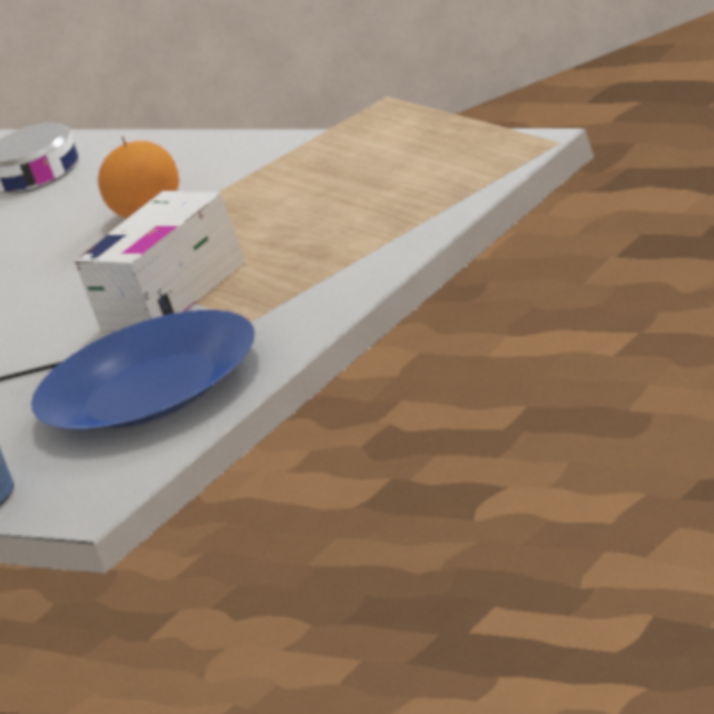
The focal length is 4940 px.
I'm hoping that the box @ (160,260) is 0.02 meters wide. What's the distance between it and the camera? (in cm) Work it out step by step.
Actual span ≈ 14.0 cm
Endpoints: (85, 285), (232, 229)
Apparent span = √((232 − 85)² + (285 − 229)²) = 157 px
Depth = focal length × actual span / apparent span = 4940 × 14.0 / 157 = 440.5 cm
